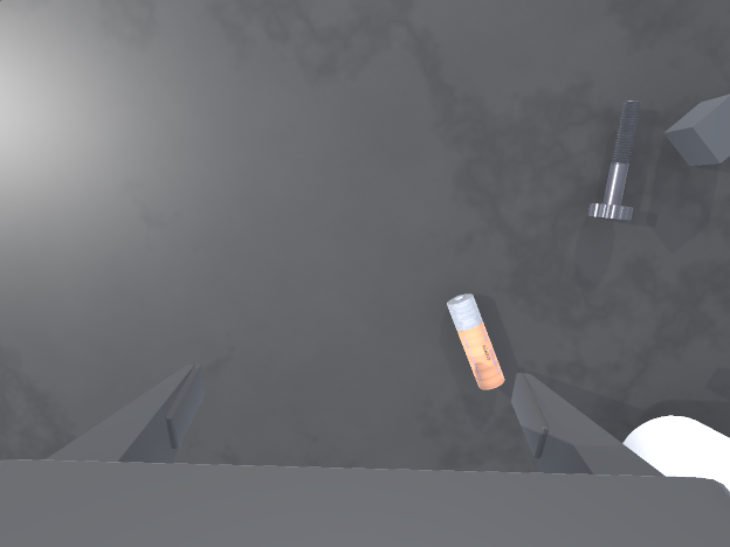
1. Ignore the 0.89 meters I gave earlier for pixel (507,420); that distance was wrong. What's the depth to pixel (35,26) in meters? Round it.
0.23 meters.
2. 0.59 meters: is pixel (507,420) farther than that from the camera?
No.
